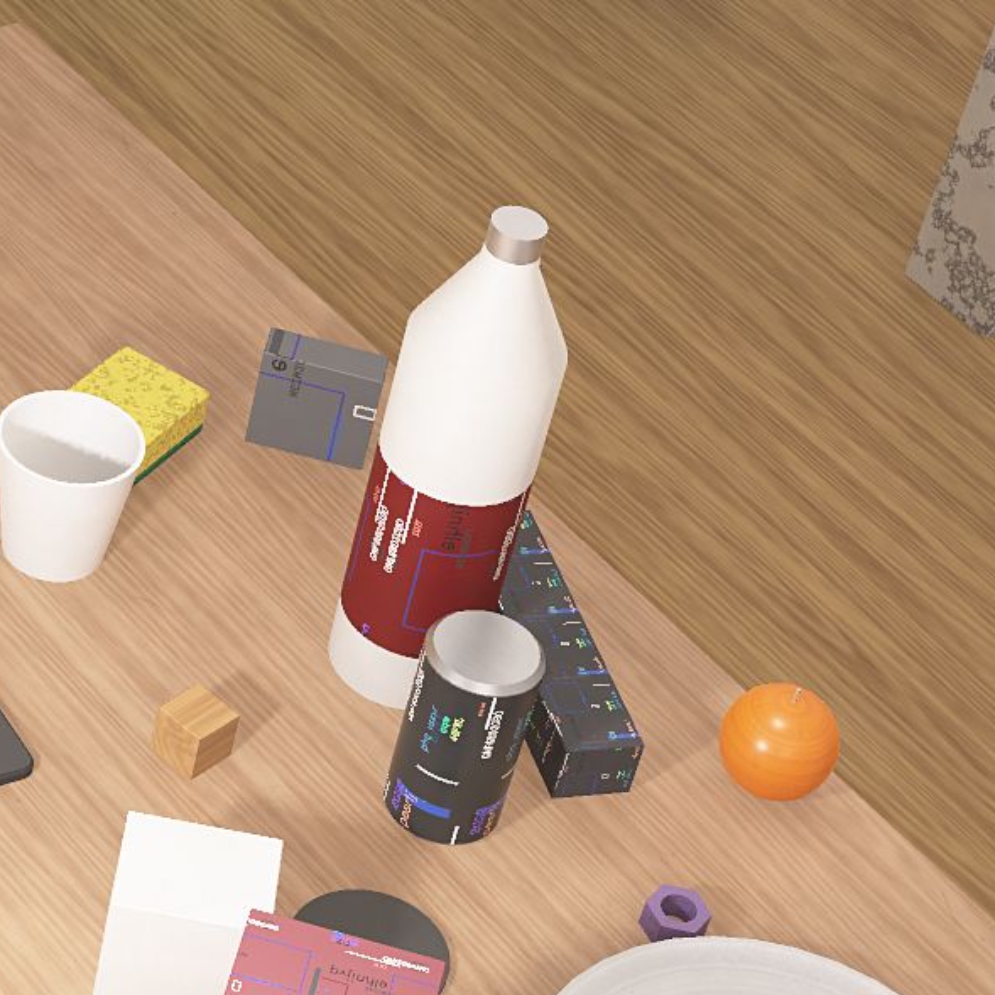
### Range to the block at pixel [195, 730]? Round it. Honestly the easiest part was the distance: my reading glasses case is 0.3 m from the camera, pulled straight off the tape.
1.8 m.

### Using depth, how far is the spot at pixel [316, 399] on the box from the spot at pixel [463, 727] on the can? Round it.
0.3 m.

